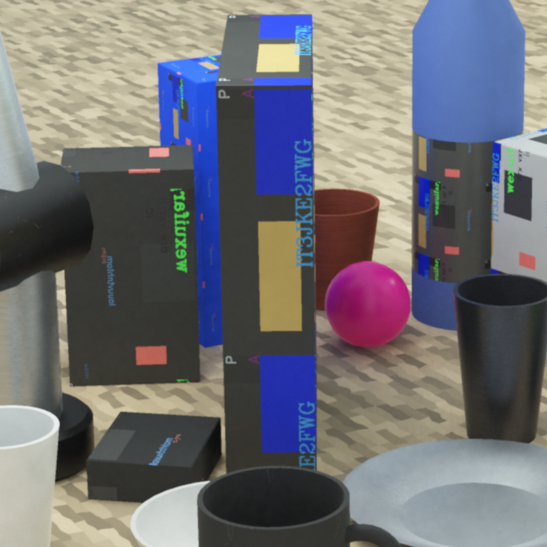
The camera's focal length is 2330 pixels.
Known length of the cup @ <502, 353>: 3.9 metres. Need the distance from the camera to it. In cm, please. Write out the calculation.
3.9 metres can't be right, so I'll go by the picture.
True size: about 11.8 cm
Opposite edges: (491, 439), (505, 274)
Size in pixels = sqrt((505 - 491)^2 + (439 - 274)^2) = 166 px
Distance from the camera = focal length * true size / size in pixels = 2330 * 11.8 / 166 = 165.6 cm
